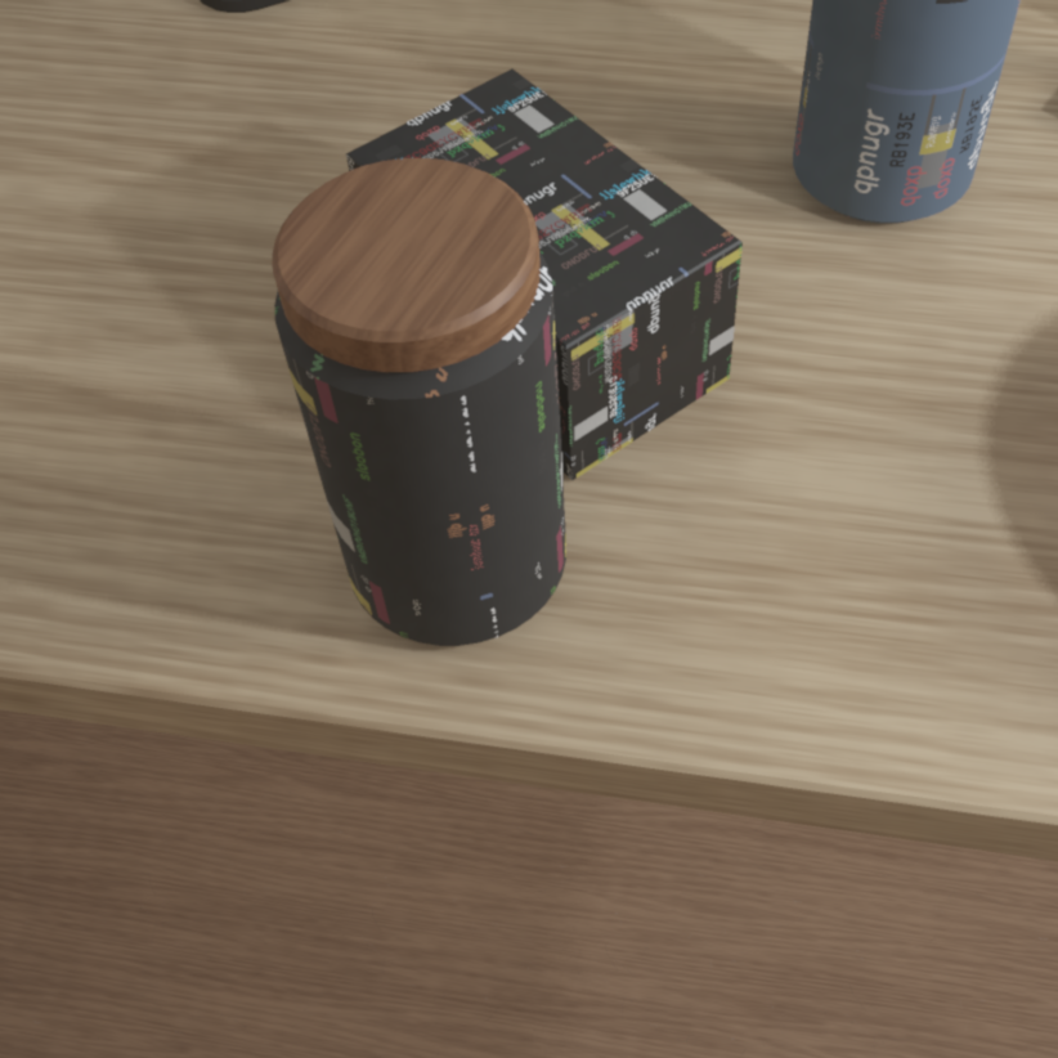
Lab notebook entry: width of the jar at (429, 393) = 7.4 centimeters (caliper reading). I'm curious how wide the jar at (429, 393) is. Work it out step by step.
True size = 7.4 cm (your figure)
There's nothing to calculate: the width is 7.4 cm.
